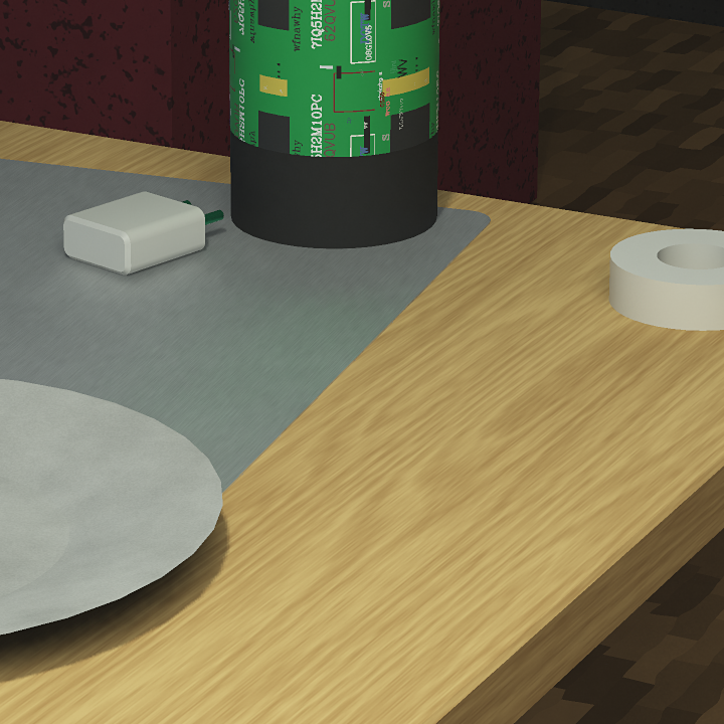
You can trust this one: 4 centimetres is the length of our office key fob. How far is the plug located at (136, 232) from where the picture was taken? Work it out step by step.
Actual size: about 5.7 cm
Edge pixels: (68, 254), (201, 211)
Size in pixels = sqrt((201 - 68)^2 + (254 - 211)^2) = 140 px
Focal length: about 3890 px
Distance from the camera = focal length * actual size / size in pixels = 3890 * 5.7 / 140 = 158.4 cm
